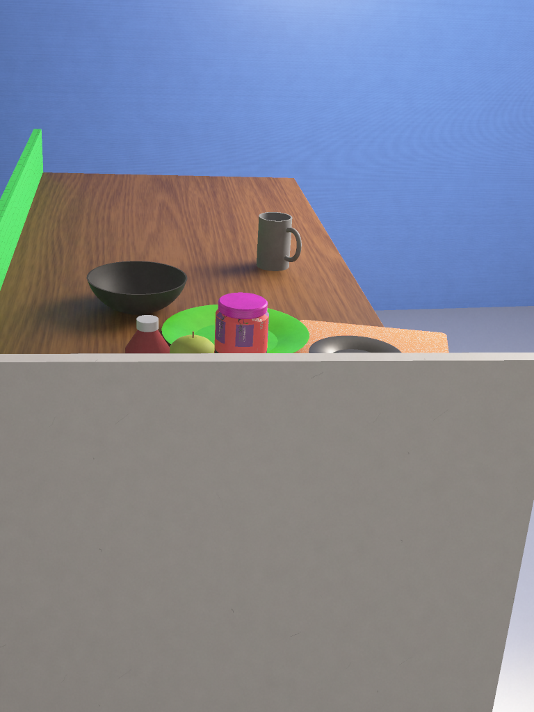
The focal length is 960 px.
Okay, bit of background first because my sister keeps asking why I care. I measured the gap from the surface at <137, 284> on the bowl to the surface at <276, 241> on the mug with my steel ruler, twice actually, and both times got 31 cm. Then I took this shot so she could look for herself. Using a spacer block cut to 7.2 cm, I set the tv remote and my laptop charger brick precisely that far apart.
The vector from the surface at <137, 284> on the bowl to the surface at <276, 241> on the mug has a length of 31 cm.
